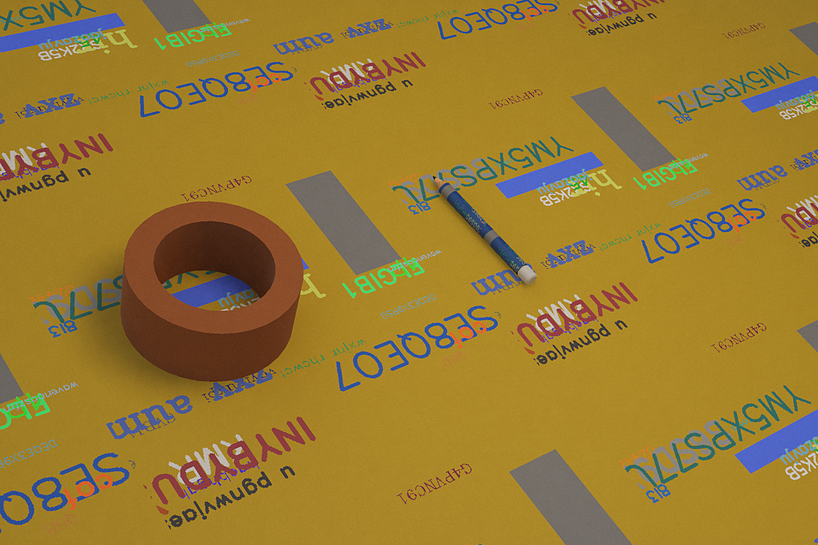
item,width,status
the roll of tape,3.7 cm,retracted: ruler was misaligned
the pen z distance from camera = 95.9 cm
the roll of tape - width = 10.8 cm
